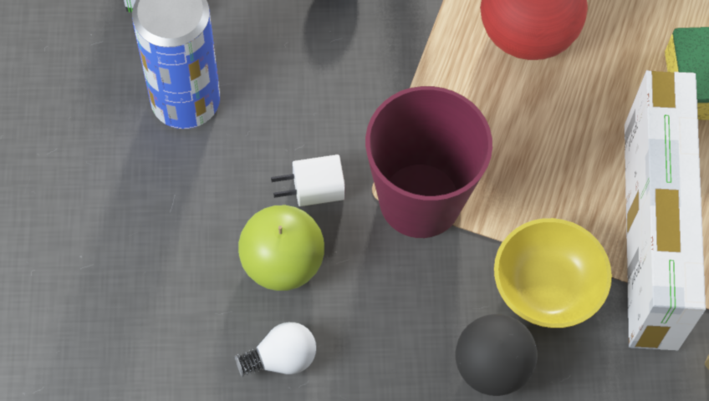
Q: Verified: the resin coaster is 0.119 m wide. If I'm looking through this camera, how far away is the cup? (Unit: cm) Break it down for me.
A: True size ≈ 8.5 cm
Endpoints: (368, 126), (473, 189)
Size in the image = √((473 - 368)² + (189 - 126)²) = 122 px
Focal length ≈ 1540 px
Depth = focal length × true size / size in the image = 1540 × 8.5 / 122 = 107.3 cm
